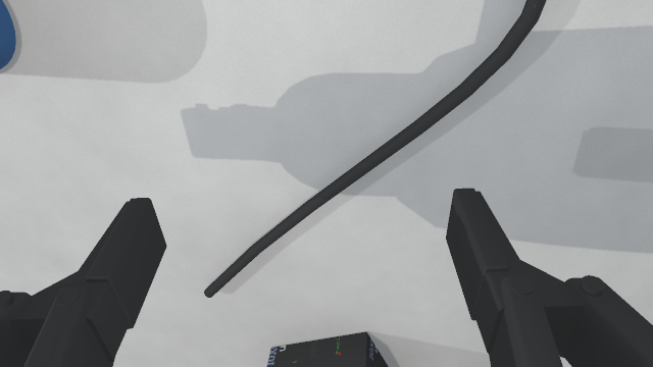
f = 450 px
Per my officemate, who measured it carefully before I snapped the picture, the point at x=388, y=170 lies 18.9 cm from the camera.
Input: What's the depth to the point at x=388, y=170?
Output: 18.9 cm.
